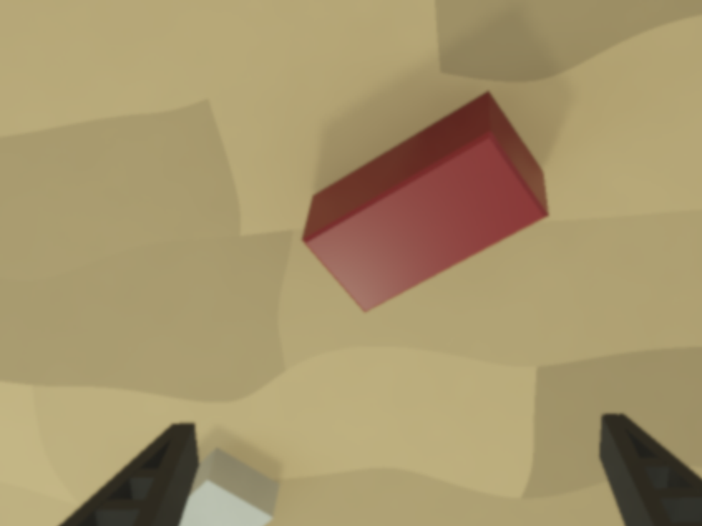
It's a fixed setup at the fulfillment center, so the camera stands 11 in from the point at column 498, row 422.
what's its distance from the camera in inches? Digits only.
11
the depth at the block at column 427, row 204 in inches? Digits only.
8.5
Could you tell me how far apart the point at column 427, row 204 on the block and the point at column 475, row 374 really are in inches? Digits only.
2.9
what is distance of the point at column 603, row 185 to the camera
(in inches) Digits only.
9.1
